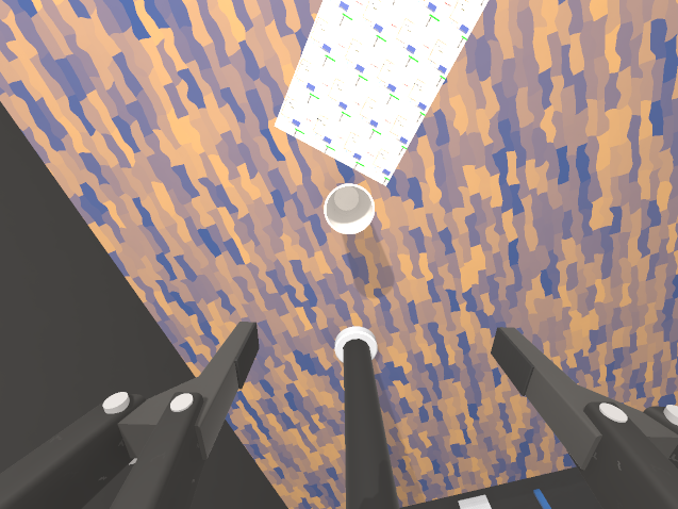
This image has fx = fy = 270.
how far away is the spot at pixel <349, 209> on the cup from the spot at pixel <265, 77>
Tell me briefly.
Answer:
roughly 24.2 cm
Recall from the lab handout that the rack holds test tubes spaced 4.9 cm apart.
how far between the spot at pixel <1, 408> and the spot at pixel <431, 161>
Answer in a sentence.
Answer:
I'd say 70.4 cm.
